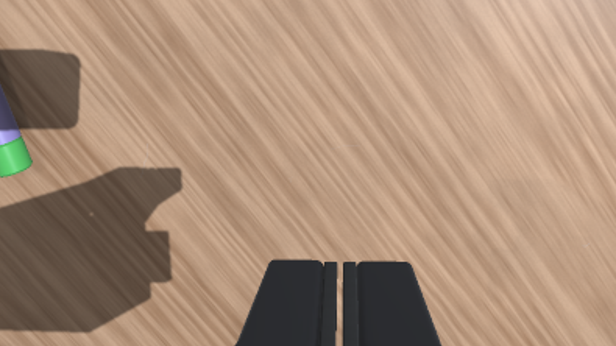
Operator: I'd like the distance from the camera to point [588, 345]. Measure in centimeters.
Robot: 30.3 centimetres
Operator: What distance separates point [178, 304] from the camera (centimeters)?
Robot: 31.1 centimetres
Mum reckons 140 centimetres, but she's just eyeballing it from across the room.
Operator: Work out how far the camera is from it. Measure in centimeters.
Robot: 31.1 centimetres
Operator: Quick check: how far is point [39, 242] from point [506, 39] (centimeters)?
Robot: 22.2 centimetres
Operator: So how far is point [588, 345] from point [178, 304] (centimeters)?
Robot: 19 centimetres
